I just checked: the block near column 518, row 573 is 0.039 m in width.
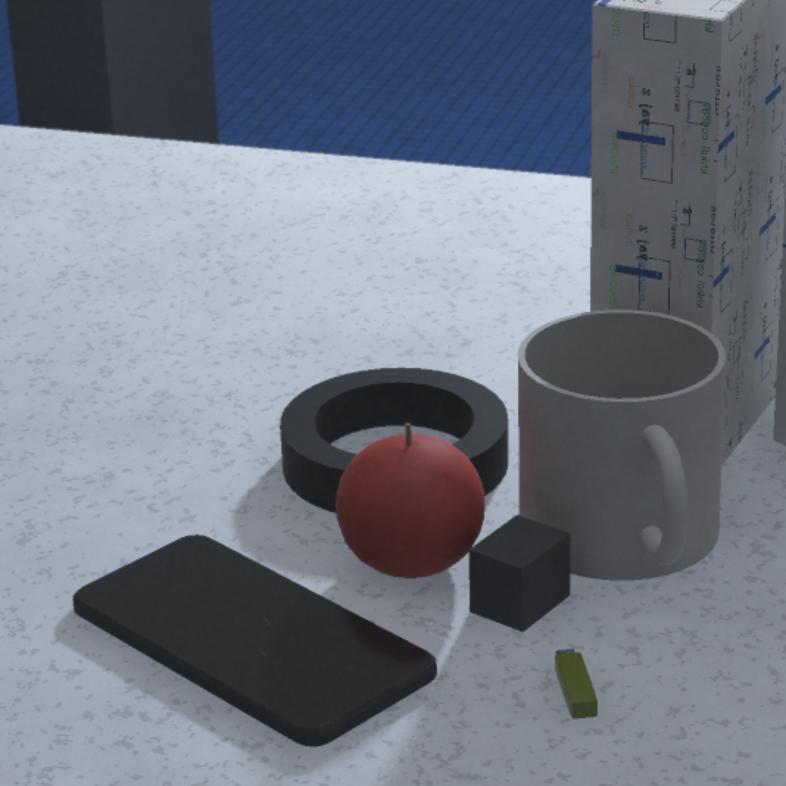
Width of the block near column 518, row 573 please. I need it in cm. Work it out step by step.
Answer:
Actual size ≈ 3.9 cm (your figure)
So the width is 3.9 cm.
